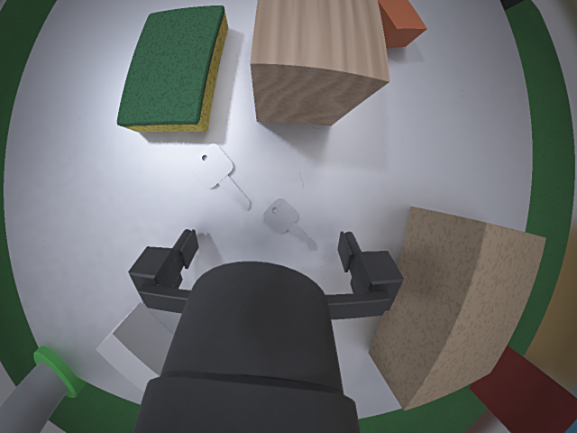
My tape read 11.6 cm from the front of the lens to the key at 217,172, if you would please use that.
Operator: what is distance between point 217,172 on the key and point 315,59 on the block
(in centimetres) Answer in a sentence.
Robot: The vector from point 217,172 on the key to point 315,59 on the block has a length of 8 cm.
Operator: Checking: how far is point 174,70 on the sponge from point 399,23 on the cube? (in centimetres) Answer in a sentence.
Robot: The straight-line distance between point 174,70 on the sponge and point 399,23 on the cube is 12.9 cm.
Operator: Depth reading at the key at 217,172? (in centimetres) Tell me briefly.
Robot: The camera depth at the key at 217,172 is 11.6 cm.
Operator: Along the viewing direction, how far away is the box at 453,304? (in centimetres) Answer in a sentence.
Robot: Along the camera's viewing axis, the box at 453,304 is 8.4 cm out.
